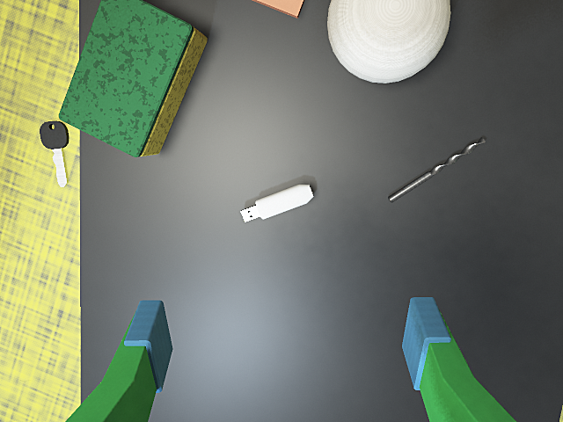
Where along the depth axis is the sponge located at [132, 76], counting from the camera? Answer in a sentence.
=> The sponge located at [132, 76] sits about 267 millimeters away.
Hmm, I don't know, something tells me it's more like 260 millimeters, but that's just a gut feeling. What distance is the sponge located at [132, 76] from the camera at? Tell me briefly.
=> Roughly 267 millimeters.
